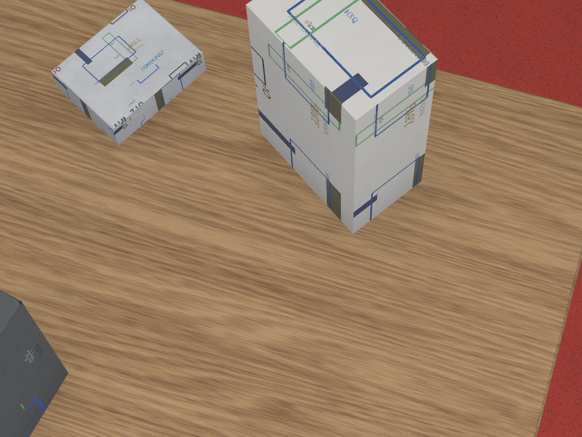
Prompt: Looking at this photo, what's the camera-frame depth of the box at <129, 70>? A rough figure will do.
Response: 91 cm

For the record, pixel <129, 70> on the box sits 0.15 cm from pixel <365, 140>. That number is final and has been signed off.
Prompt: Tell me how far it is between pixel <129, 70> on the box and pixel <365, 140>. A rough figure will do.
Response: About 22 cm, going by the photo. Is 0.15 cm a typo?

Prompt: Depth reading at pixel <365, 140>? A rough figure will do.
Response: 77 cm

